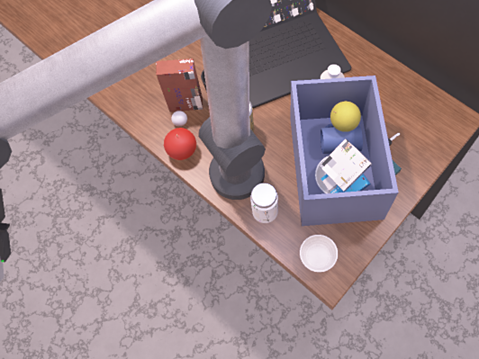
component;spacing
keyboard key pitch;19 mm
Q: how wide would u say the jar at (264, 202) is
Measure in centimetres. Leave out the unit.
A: 5.8
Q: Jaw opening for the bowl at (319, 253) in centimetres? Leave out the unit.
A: 8.5
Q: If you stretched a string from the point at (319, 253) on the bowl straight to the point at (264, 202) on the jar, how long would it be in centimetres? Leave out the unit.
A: 18.5
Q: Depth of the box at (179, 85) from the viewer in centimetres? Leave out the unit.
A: 128
